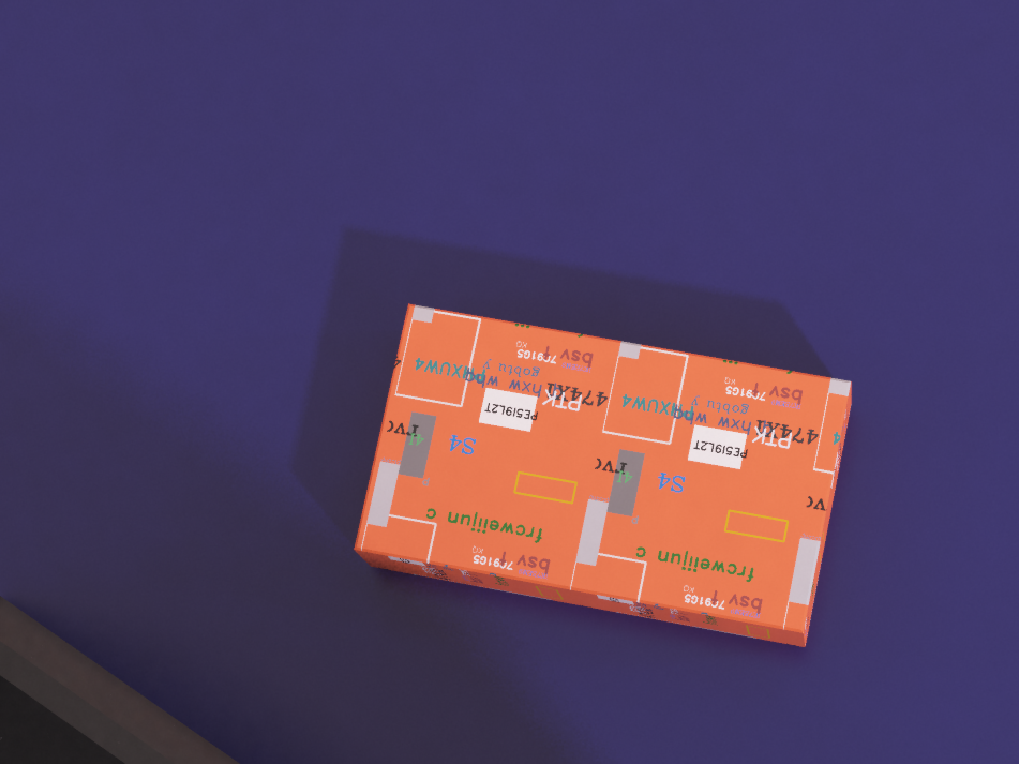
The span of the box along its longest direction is 142 millimetres.
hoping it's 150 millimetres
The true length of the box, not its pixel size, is 142 millimetres.
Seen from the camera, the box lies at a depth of 856 millimetres.
